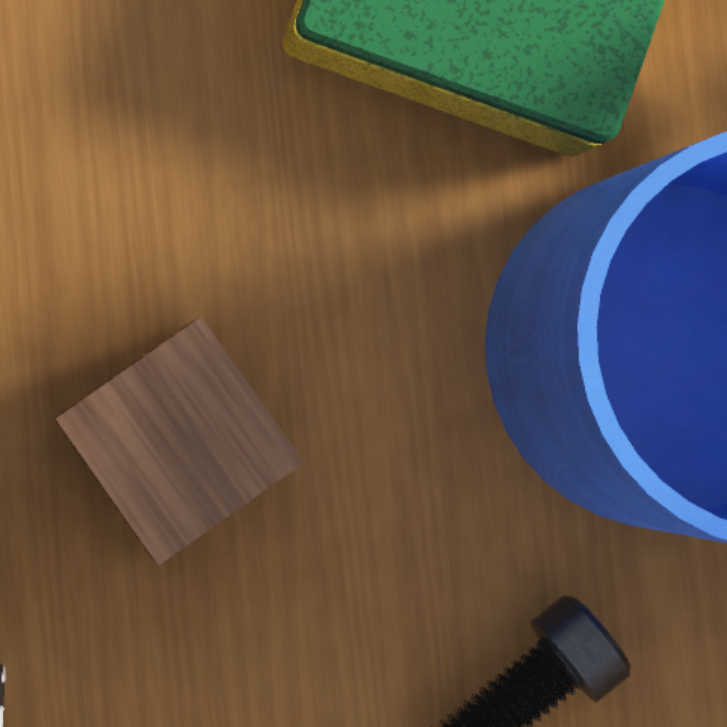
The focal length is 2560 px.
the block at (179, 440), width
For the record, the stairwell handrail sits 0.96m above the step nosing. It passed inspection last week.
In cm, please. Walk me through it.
Depth ≈ 44.8 cm
Opposite edges: (104, 492), (252, 389)
Size in the image = √((252 − 104)² + (492 − 389)²) = 180 px
Actual size = depth × size in the image / focal length = 44.8 × 180 / 2560 = 3.1 cm
